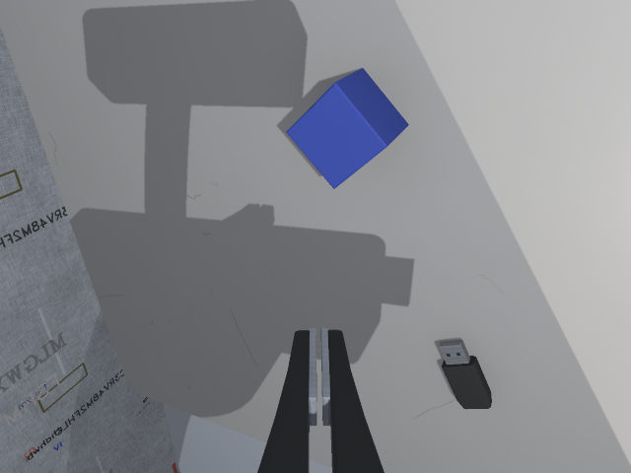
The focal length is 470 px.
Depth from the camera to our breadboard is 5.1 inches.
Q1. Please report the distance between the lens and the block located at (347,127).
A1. approximately 7.1 inches

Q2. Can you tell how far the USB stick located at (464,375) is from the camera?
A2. approximately 9.5 inches

